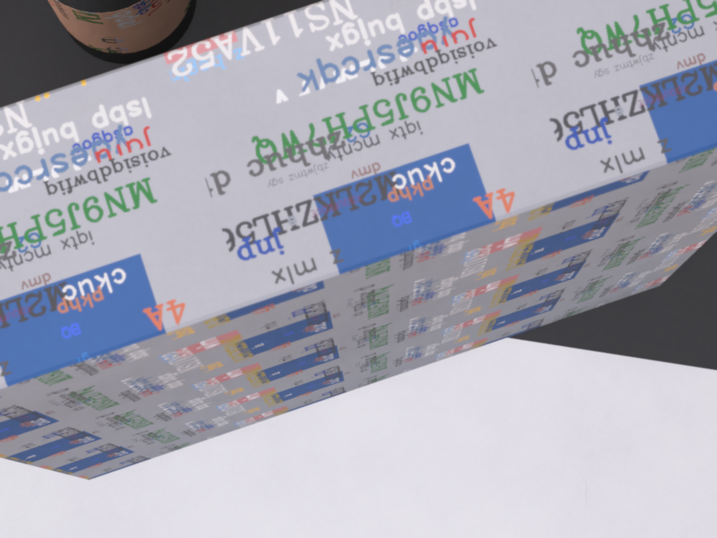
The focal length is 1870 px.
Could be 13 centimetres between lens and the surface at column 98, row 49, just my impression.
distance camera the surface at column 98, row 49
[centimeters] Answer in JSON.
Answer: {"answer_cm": 65.1}
